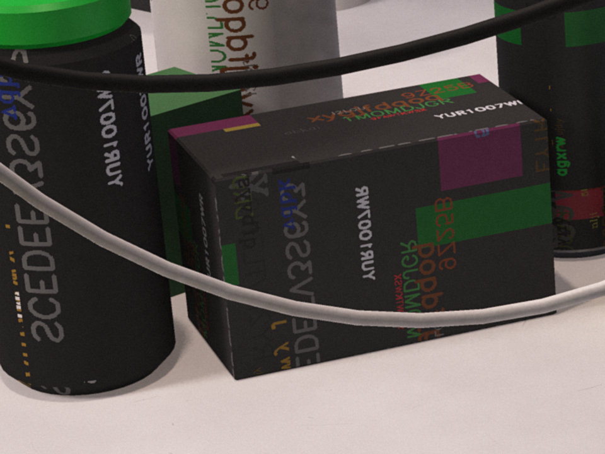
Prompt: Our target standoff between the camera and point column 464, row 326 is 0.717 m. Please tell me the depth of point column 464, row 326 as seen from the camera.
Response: Approximately 0.88 m.

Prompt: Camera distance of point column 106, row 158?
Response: Approximately 0.827 m.

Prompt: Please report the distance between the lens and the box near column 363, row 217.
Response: Approximately 0.854 m.

